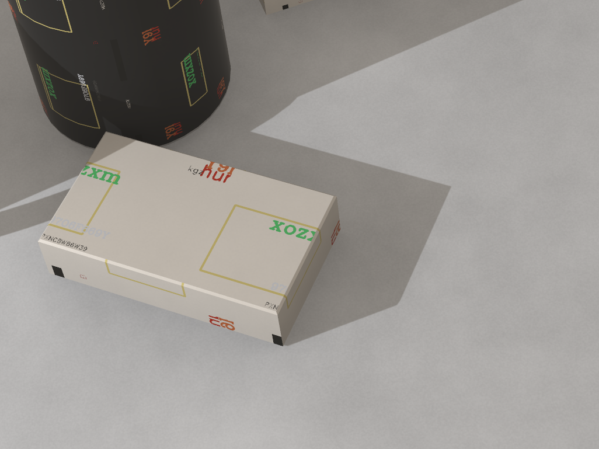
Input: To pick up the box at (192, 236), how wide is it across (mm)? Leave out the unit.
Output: 55
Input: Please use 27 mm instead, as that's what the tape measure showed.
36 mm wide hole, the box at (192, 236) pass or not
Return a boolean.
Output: True
